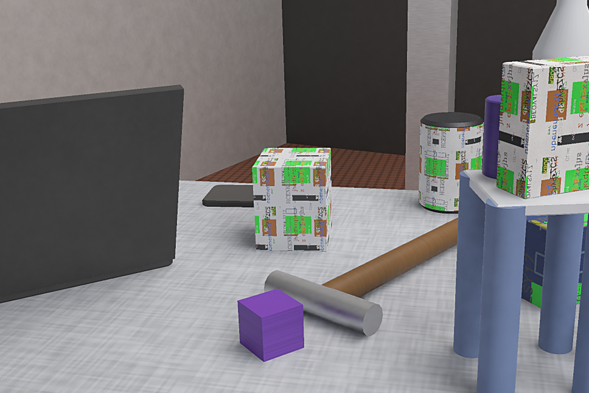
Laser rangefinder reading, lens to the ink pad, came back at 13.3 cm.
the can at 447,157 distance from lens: 84.7 cm
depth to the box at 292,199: 75.3 cm
